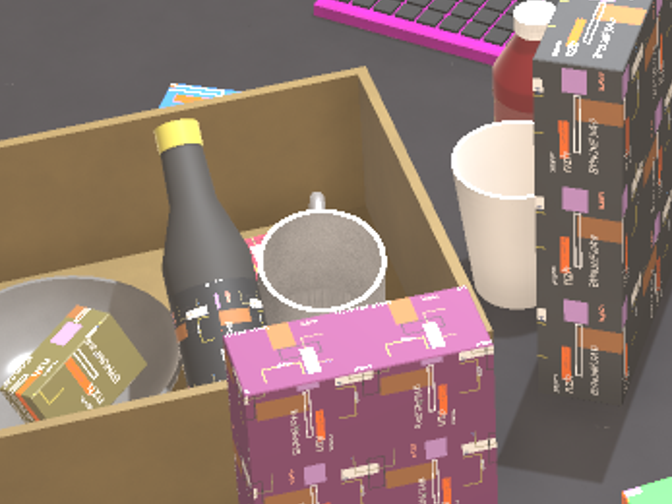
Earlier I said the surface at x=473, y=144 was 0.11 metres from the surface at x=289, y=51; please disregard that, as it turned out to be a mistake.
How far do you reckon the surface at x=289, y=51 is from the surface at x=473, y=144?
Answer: 0.31 metres
